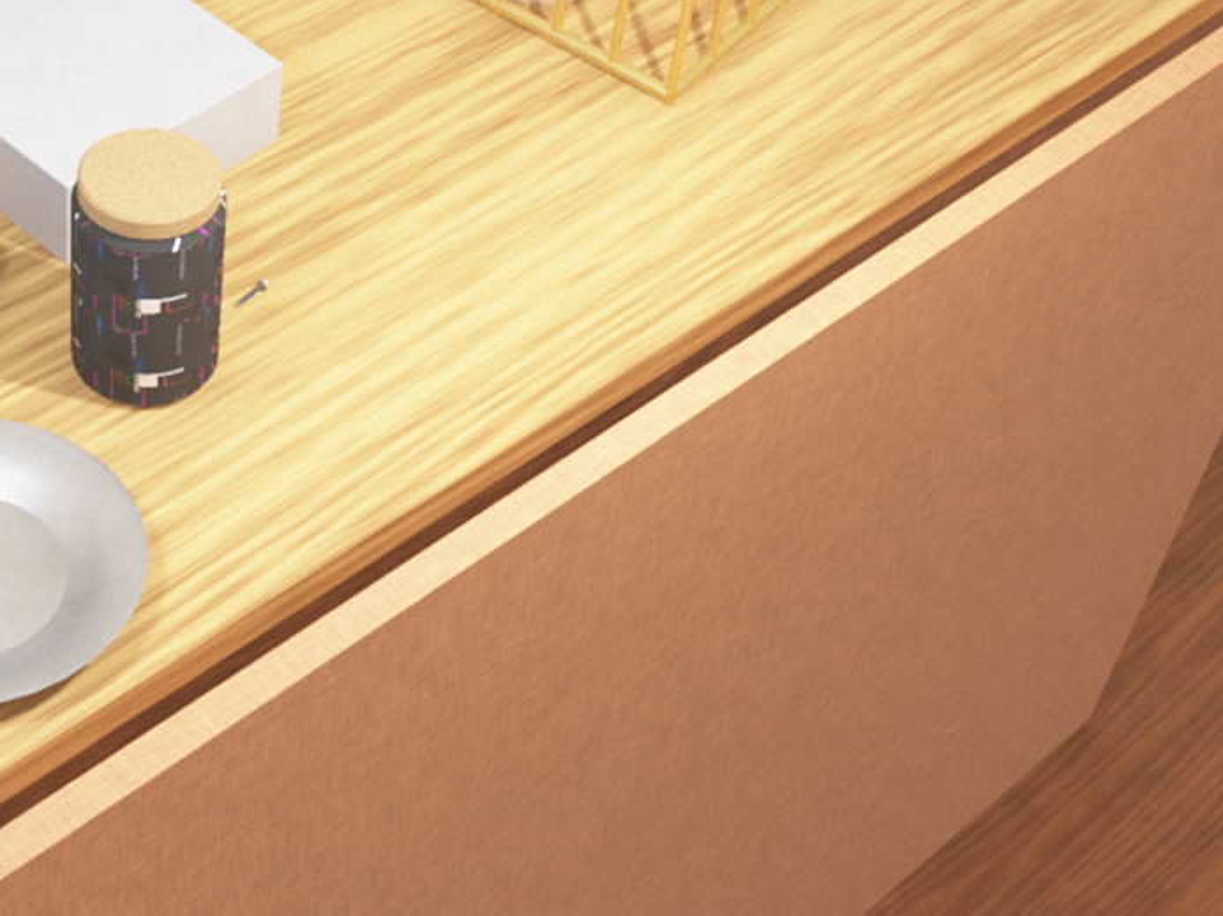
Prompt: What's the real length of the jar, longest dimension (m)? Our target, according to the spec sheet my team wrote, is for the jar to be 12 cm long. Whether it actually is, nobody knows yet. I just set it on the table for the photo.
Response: 0.16 meters

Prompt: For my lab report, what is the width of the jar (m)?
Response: 0.08 meters

